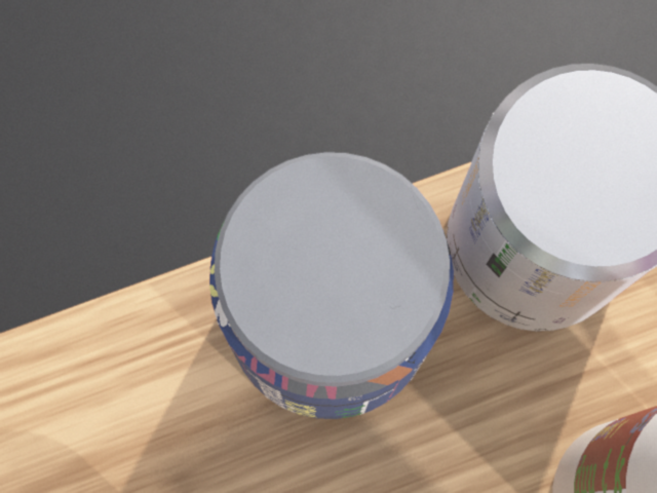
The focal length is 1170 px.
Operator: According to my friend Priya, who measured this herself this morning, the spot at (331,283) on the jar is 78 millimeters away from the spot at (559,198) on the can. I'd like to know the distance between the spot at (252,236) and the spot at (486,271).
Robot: around 95 millimeters
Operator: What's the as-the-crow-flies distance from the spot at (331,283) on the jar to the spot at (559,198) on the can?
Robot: 78 millimeters
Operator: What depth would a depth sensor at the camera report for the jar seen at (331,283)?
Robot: around 372 millimeters
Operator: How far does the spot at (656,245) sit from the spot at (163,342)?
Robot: around 203 millimeters
